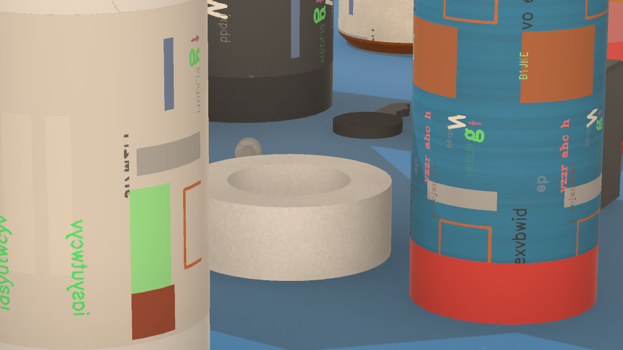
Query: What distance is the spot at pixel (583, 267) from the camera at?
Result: 0.52 m
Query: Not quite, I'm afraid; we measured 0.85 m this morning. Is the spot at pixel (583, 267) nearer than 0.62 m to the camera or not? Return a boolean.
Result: false
